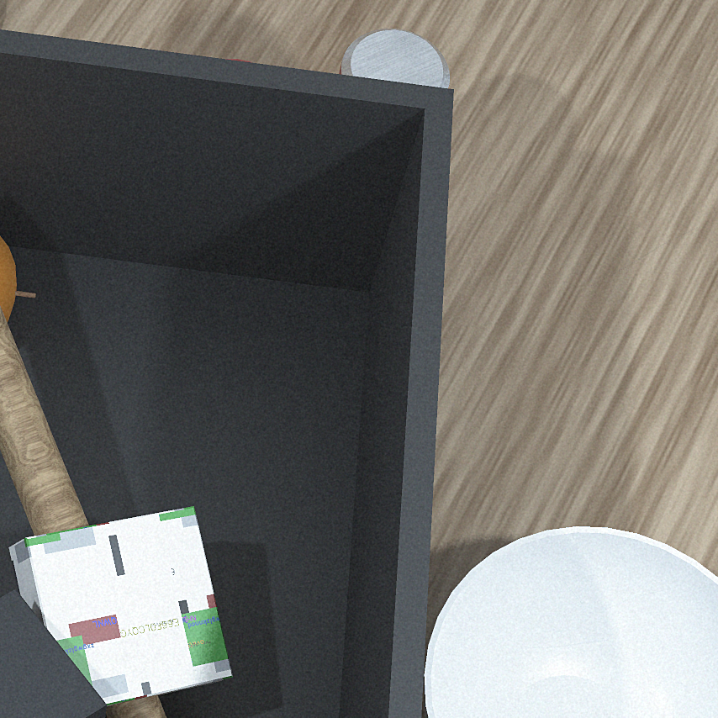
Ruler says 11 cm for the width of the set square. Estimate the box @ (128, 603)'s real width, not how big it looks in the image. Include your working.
Depth: about 93.1 cm
Edges: (46, 626), (212, 589)
Apparent size = sqrt((212 - 46)^2 + (626 - 589)^2) = 170 px
Focal length: about 2100 px
Actual size = depth * apparent size / focal length = 93.1 * 170 / 2100 = 7.5 cm
